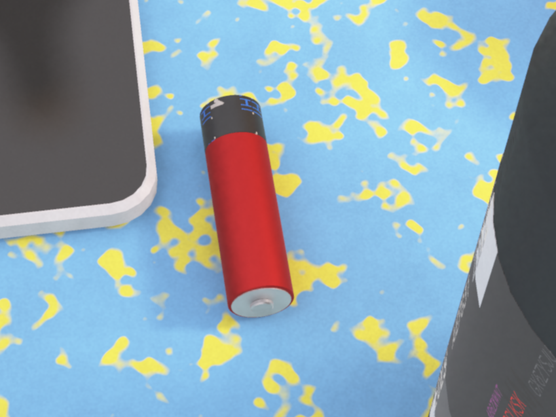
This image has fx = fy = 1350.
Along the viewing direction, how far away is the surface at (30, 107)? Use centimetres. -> 31.2 cm
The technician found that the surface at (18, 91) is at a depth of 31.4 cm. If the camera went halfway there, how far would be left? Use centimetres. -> 15.7 cm
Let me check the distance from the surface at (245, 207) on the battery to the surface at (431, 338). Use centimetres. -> 4.9 cm
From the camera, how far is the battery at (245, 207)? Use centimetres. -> 29.2 cm
